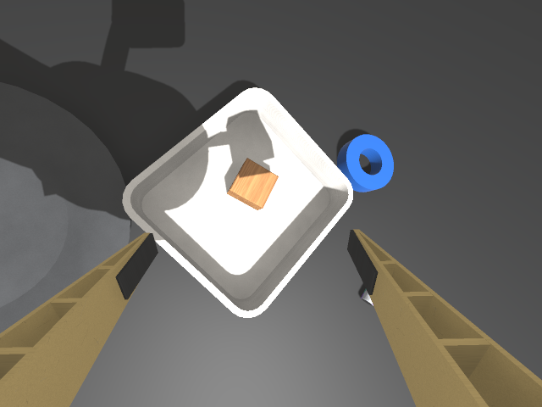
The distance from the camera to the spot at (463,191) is 34 cm.
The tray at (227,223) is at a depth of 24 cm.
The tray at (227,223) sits 24 cm from the camera.
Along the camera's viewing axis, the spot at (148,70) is 23.9 cm out.
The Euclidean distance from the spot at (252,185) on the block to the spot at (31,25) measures 24.6 cm.
